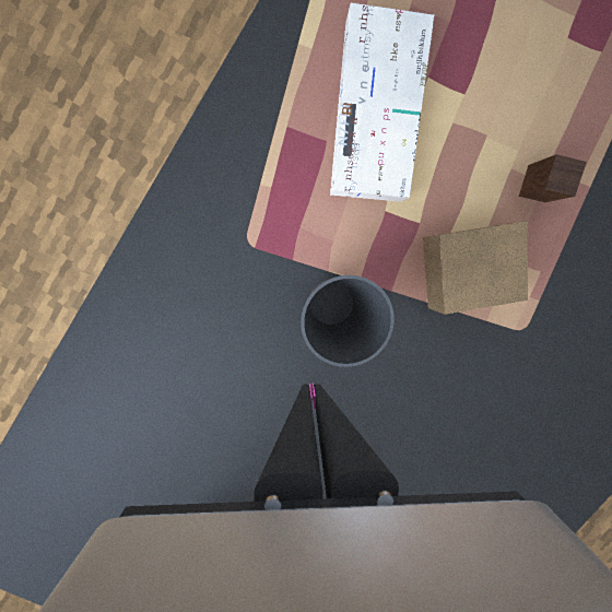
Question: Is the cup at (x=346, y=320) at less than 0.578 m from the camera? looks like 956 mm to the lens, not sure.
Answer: Yes

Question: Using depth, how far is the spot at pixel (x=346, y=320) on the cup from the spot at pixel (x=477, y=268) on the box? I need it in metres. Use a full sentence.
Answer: The spot at pixel (x=346, y=320) on the cup and the spot at pixel (x=477, y=268) on the box are 0.16 m apart.

